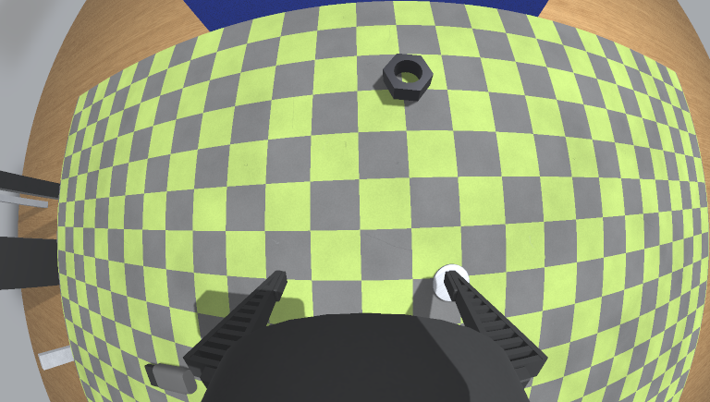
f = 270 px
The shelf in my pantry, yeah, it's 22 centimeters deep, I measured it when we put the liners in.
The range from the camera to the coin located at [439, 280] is 14 centimeters.
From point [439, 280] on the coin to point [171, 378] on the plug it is 20 centimeters.
